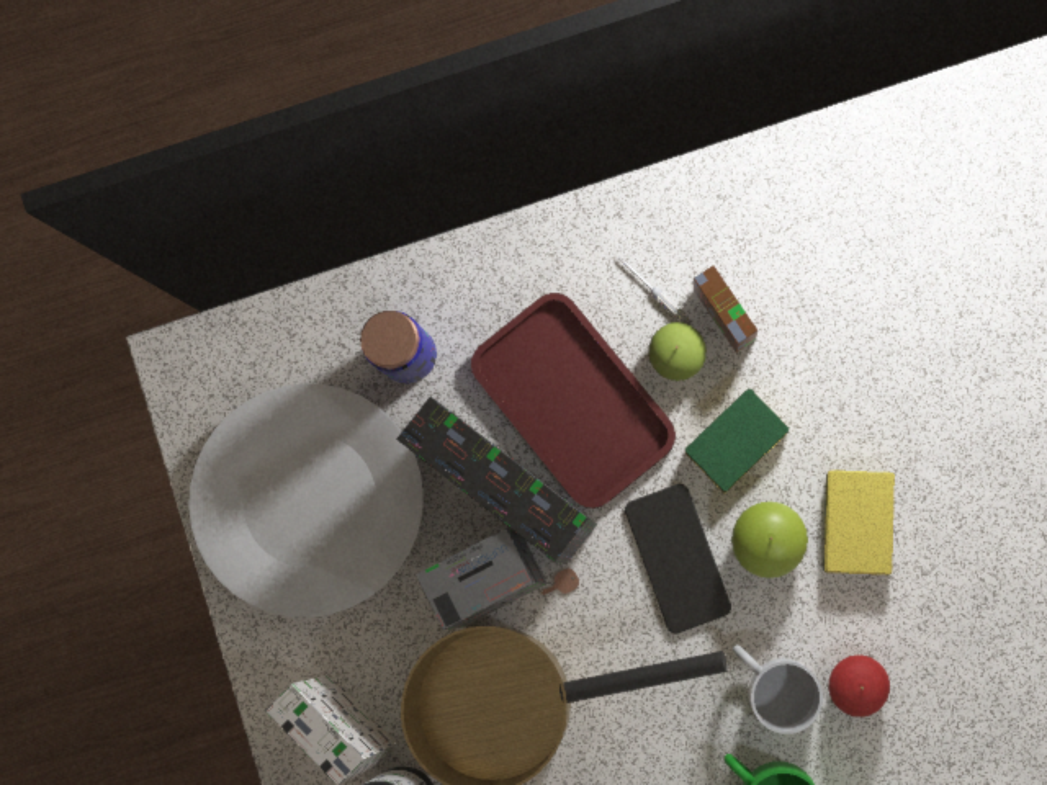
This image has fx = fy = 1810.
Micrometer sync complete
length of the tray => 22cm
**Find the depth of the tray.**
Depth: 197cm.

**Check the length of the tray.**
It's 22cm, as stated.

